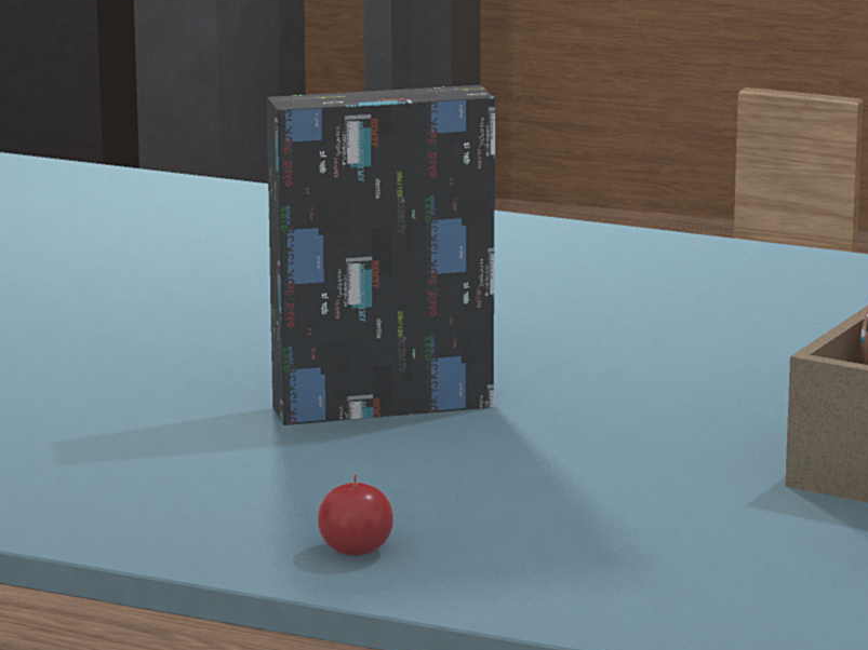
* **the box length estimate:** 0.31 m
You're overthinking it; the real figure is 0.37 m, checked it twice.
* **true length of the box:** 0.37 m
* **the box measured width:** 0.25 m
